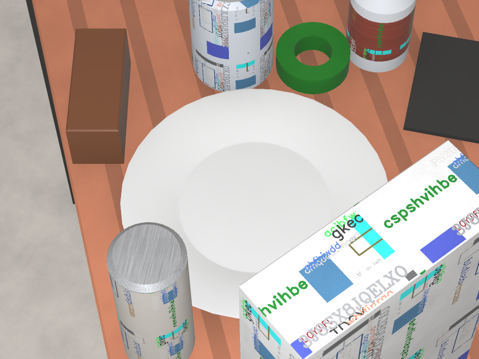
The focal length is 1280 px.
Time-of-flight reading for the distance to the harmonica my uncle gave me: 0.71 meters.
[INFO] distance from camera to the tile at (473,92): 1.06 meters.
